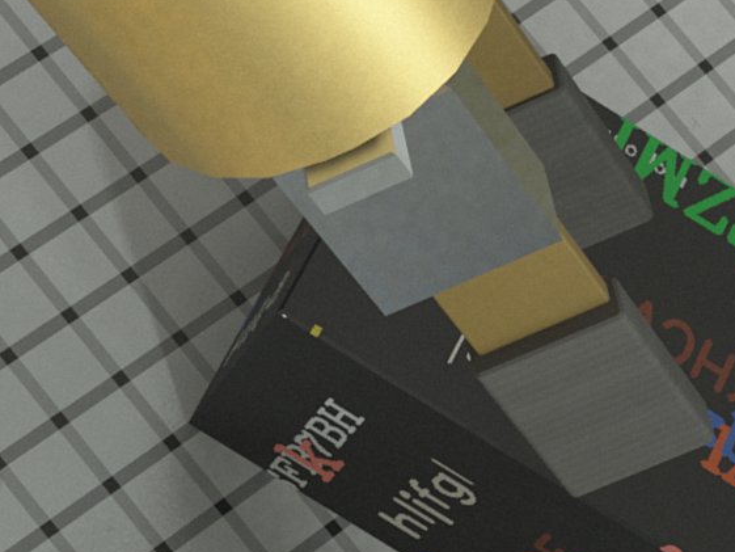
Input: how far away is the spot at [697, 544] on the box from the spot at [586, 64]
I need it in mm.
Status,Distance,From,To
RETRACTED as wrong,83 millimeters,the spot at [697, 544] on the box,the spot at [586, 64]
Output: 165 millimeters.
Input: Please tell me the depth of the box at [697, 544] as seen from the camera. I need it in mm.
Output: 789 millimeters.
